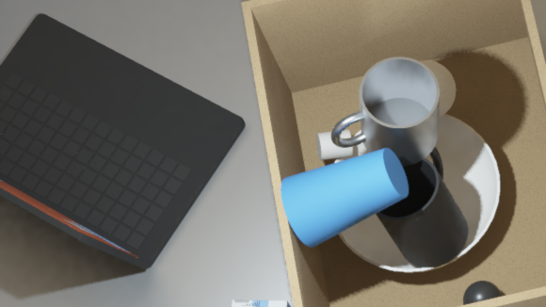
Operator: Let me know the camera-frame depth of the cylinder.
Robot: 7.4 ft
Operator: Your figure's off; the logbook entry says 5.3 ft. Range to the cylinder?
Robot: 5.3 ft
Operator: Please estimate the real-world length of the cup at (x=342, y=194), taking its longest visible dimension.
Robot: 0.3 ft
